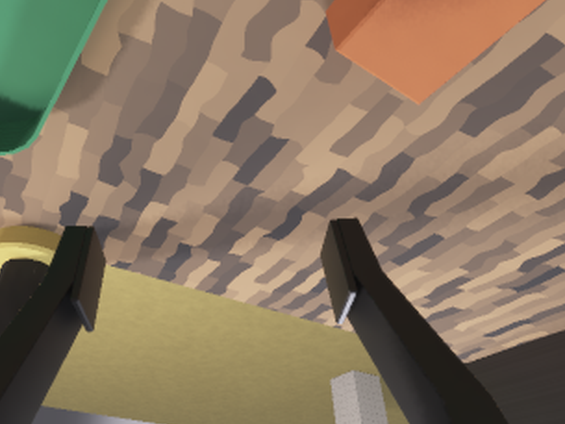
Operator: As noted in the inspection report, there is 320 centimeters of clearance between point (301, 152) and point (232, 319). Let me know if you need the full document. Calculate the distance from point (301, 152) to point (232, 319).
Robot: 320 centimeters
